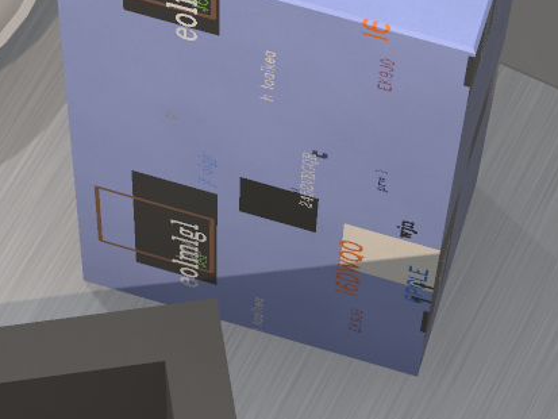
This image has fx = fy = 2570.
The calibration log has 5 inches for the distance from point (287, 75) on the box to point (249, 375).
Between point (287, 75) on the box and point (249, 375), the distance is 5 inches.
